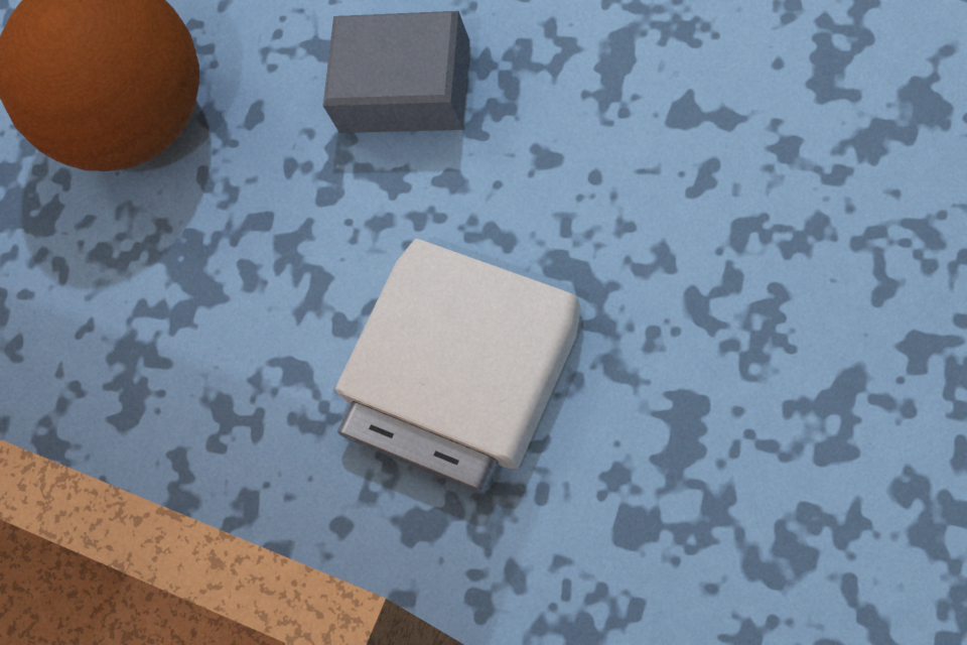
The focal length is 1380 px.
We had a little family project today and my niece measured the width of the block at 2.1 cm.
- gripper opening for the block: 2.1 cm
